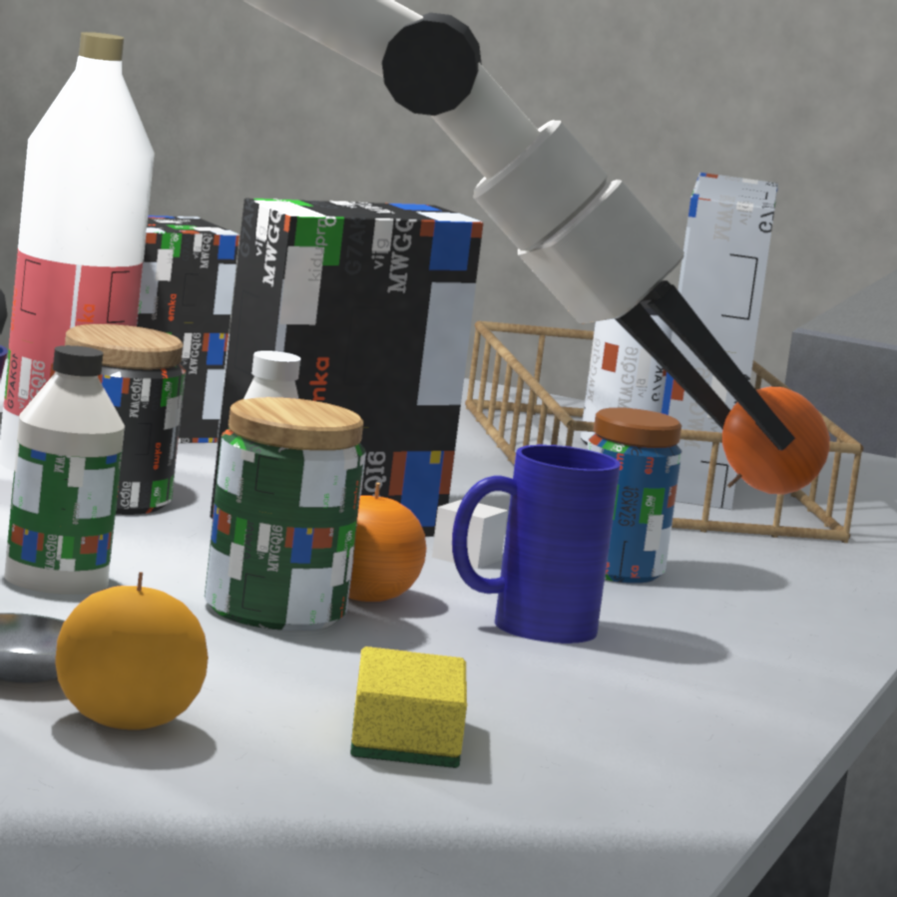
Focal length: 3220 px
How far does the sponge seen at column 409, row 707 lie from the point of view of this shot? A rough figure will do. 1.7 m
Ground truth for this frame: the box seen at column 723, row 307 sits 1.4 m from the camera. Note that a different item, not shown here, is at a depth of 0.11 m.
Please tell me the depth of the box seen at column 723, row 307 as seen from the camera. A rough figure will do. 1.4 m
